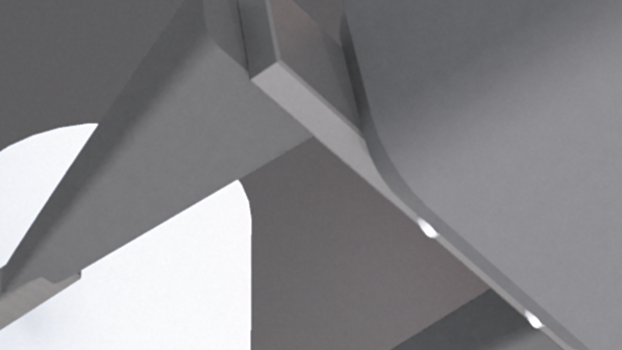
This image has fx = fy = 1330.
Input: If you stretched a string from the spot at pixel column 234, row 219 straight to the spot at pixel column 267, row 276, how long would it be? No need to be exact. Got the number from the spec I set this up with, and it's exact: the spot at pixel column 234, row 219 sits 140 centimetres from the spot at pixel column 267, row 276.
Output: 140 centimetres
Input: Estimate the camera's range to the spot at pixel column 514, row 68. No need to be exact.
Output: 22 centimetres
